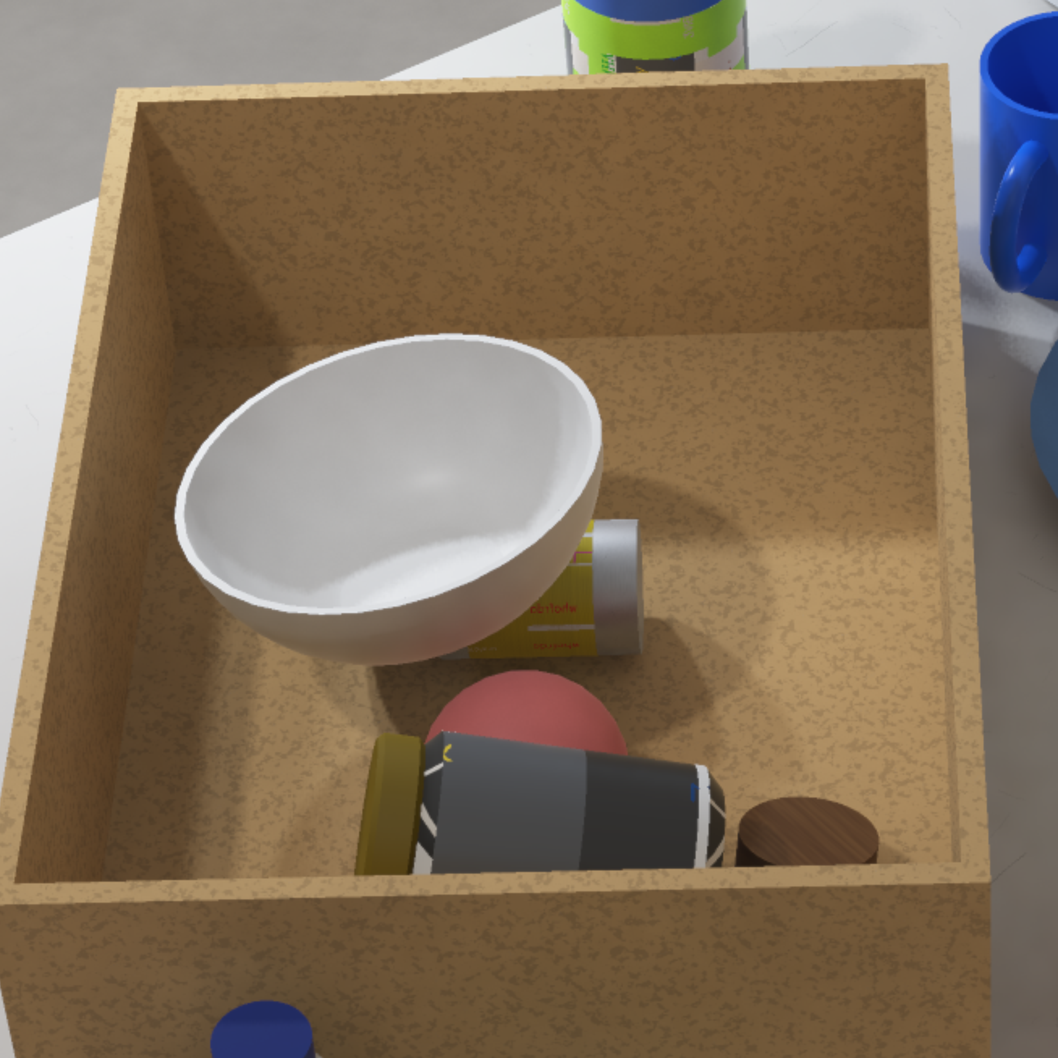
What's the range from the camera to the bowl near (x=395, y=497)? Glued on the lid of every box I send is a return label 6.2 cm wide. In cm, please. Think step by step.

Physical span ≈ 14.2 cm
Endpoints: (190, 561), (600, 444)
Span in pixels = √((600 - 190)² + (561 - 444)²) = 426 px
Focal length ≈ 4680 px
Depth = focal length × physical span / span in pixels = 4680 × 14.2 / 426 = 156.0 cm
